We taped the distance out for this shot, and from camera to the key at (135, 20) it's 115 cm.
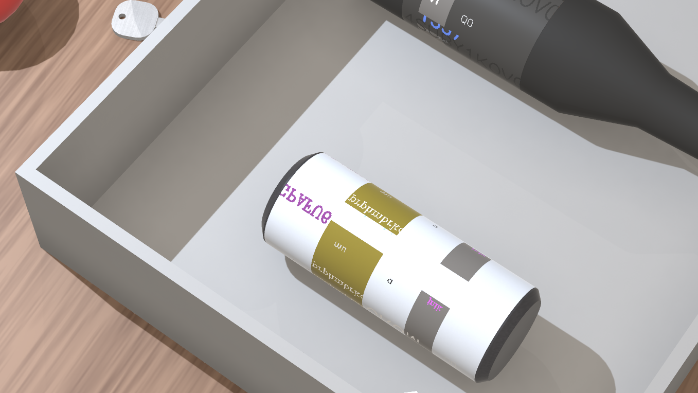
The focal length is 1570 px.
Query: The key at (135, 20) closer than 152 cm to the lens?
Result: yep
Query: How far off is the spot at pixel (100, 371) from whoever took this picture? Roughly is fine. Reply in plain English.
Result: 102 cm.
